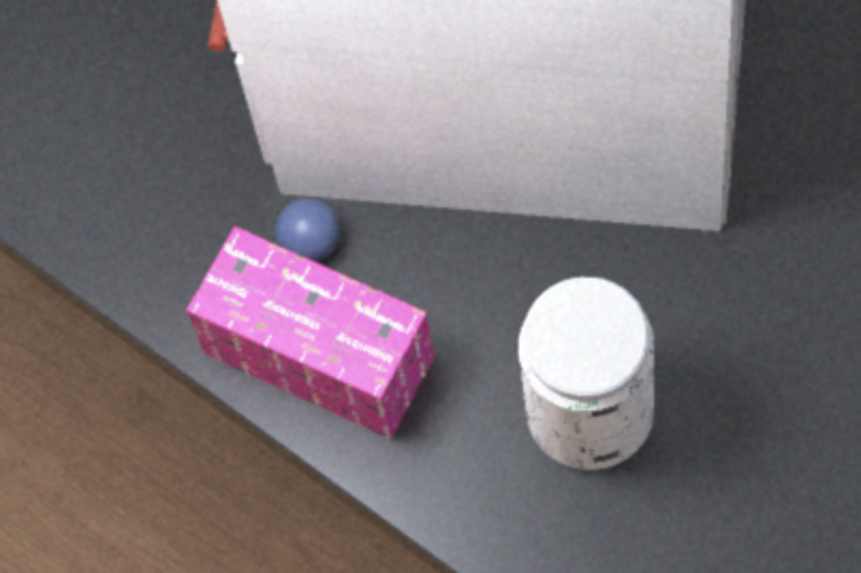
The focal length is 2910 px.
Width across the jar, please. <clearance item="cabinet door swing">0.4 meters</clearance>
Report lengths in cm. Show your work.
Distance ≈ 176.6 cm
Edges: (522, 374), (652, 374)
Size in the image = 652 − 522 = 130 px
Actual size = distance × size in the image ÷ focal length = 176.6 × 130 ÷ 2910 = 7.9 cm
